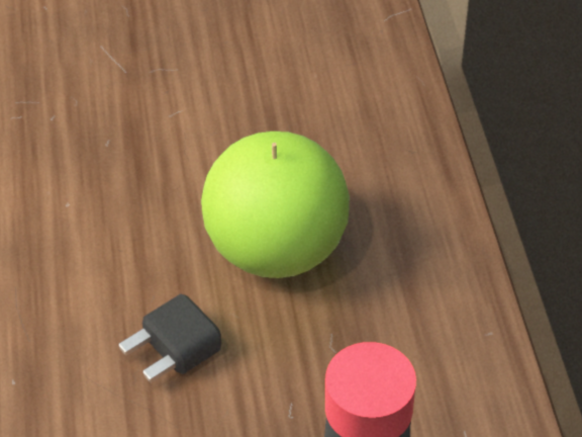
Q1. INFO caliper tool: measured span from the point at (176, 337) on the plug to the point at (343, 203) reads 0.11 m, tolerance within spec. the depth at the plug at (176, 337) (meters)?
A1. 0.738 m

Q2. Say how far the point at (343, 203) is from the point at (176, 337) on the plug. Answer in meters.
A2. 0.11 m

